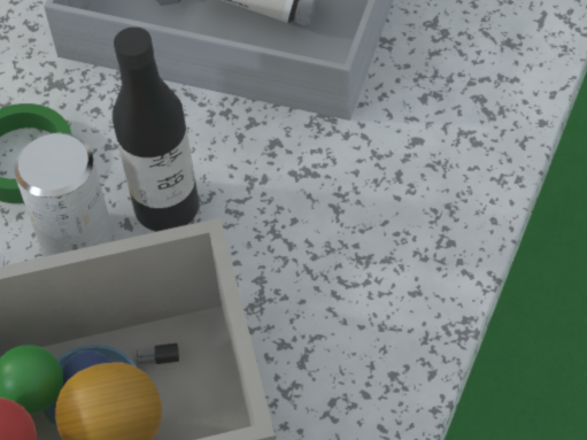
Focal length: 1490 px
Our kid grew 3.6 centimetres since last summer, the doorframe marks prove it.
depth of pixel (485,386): 198.2 centimetres
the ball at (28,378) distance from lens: 118.7 centimetres
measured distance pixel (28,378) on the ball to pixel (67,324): 9.7 centimetres
